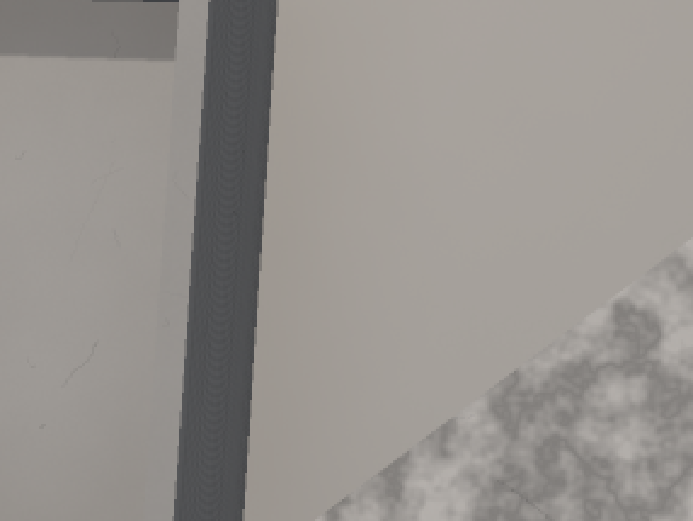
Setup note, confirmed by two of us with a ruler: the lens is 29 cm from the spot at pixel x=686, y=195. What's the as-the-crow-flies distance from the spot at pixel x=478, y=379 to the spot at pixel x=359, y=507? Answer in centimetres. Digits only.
3.7
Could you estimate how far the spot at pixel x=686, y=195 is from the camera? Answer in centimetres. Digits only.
29
